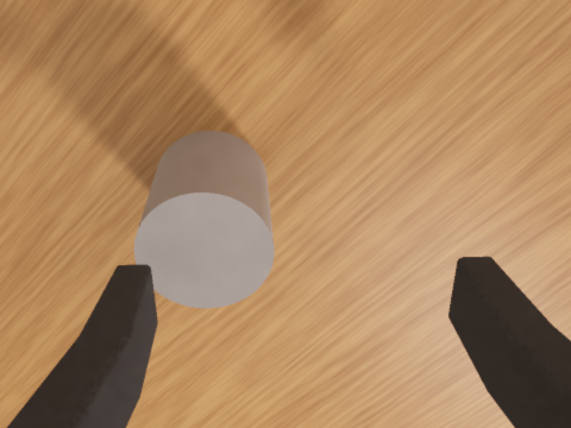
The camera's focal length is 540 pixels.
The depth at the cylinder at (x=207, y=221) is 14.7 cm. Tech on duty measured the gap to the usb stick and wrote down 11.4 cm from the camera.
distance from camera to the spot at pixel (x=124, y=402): 11.5 cm
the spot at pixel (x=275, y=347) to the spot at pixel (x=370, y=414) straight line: 6.2 cm
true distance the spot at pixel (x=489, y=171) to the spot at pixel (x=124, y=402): 14.6 cm
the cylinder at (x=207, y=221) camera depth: 14.7 cm
